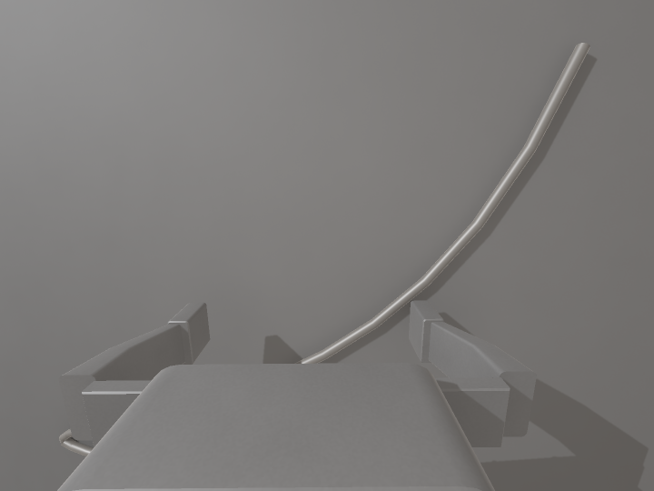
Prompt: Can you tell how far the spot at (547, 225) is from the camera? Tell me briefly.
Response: That's 150 mm.

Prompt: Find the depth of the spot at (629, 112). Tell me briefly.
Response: 138 mm from the camera.

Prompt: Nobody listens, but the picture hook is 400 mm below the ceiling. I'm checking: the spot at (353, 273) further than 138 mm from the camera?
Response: Yep.

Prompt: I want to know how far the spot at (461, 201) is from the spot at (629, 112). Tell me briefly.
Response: roughly 82 mm

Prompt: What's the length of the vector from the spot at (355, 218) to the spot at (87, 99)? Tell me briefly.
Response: 176 mm or so.

